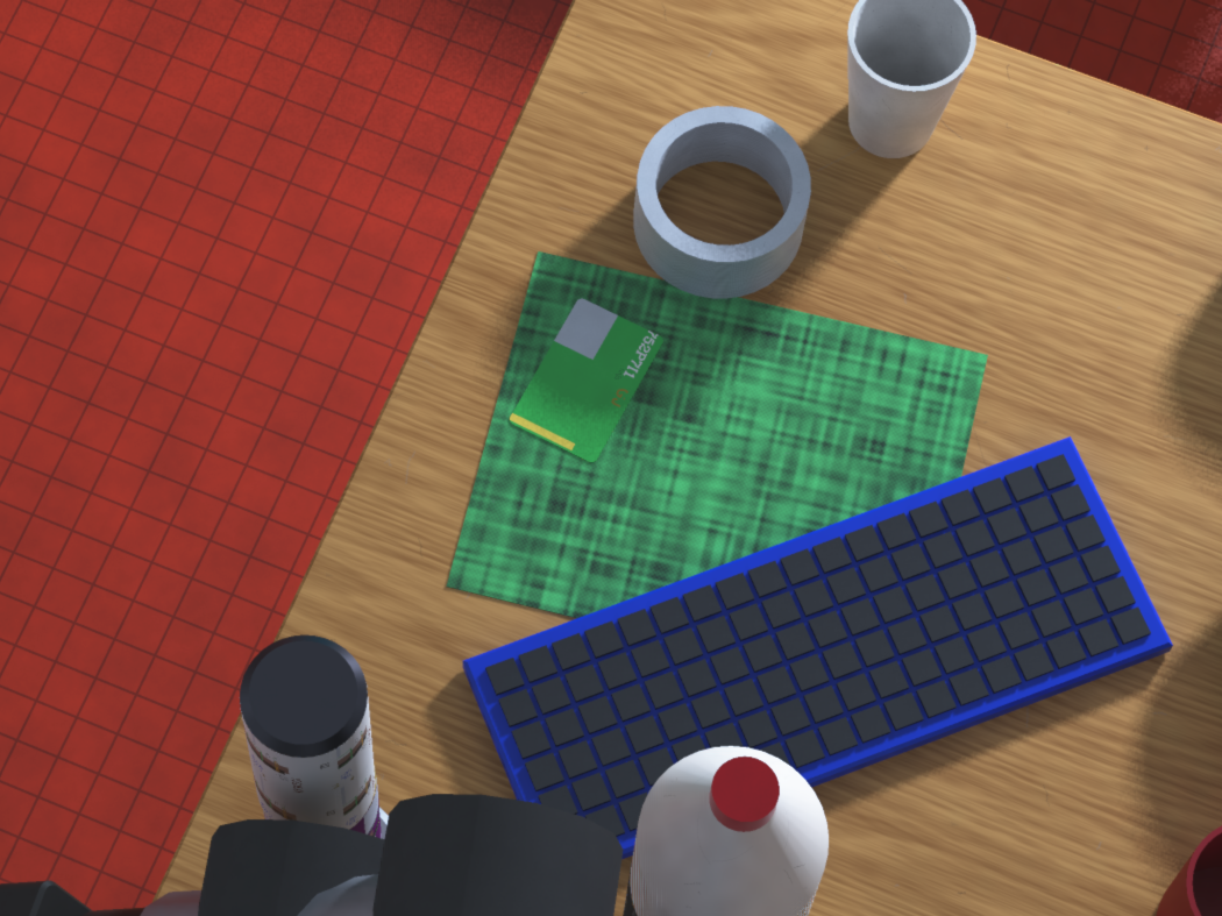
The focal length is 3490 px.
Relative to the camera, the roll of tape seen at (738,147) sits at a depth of 1.97 metres.
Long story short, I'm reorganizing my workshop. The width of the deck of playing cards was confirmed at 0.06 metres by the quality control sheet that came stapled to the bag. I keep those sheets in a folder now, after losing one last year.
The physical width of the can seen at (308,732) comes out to 0.05 metres.
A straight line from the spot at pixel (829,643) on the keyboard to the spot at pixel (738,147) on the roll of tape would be 0.3 metres long.
